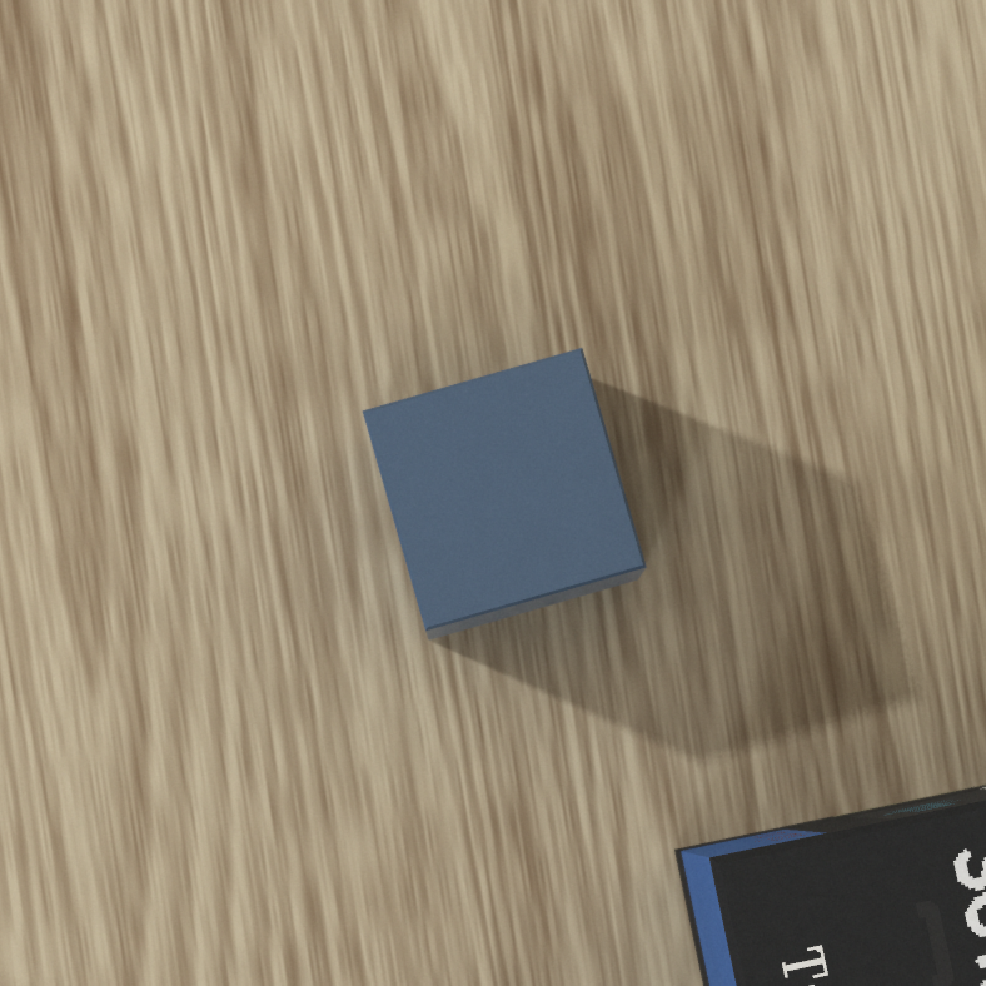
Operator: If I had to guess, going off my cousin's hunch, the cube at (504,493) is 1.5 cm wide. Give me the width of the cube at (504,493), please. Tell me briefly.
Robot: That'd be about 2.6 cm.
